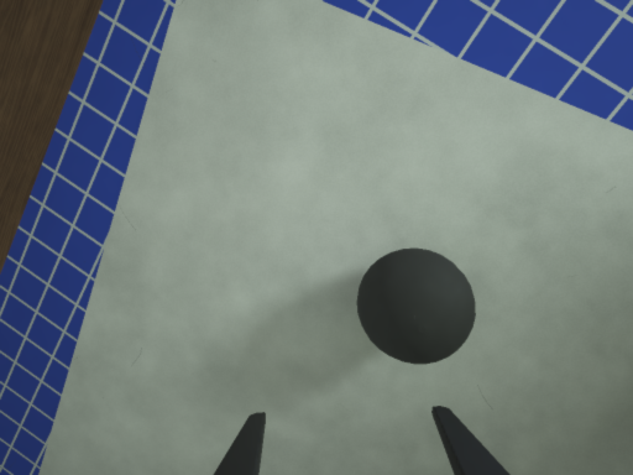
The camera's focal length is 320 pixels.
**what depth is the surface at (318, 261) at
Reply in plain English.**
Estimated at 19cm.

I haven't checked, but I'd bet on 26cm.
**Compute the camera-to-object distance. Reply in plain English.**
It's 19cm away.

